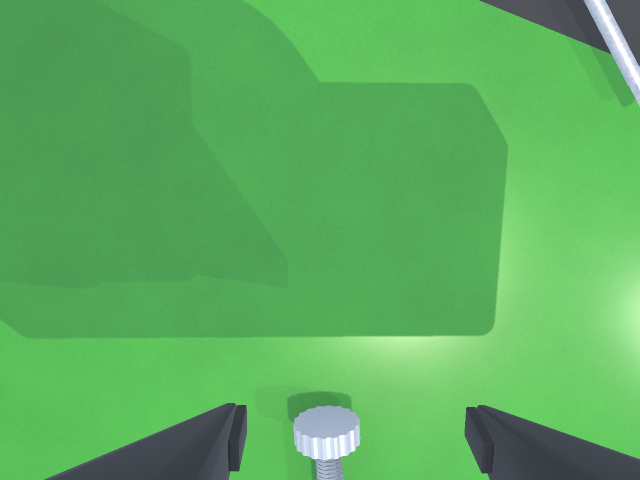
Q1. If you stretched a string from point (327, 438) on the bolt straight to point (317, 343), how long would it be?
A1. 28 millimeters

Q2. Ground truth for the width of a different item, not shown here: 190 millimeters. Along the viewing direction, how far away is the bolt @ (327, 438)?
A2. 168 millimeters

